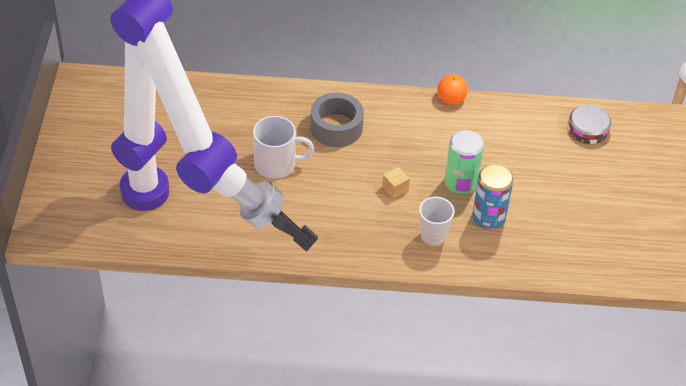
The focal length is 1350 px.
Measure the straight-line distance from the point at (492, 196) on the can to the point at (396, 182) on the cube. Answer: 0.2 metres
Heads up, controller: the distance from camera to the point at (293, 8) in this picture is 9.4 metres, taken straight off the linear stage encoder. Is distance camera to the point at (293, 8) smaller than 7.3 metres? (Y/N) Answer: N
